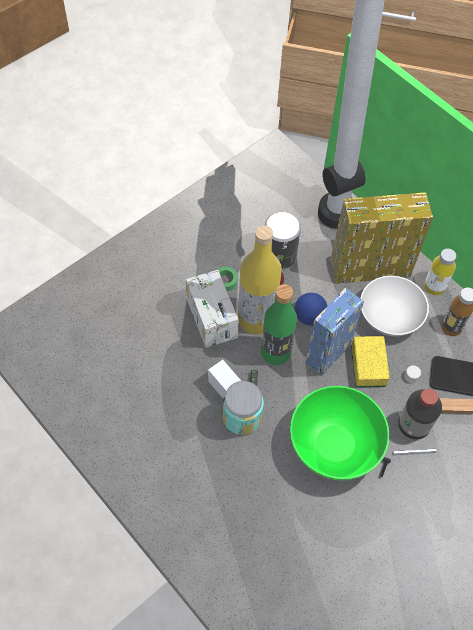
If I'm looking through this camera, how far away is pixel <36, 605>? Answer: 2.2 m
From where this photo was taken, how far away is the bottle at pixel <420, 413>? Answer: 1.51 m
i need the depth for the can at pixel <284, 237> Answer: 1.67 m
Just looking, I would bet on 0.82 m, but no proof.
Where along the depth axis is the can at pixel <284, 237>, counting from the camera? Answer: 1.67 m
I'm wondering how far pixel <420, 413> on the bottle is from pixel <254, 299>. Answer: 0.37 m
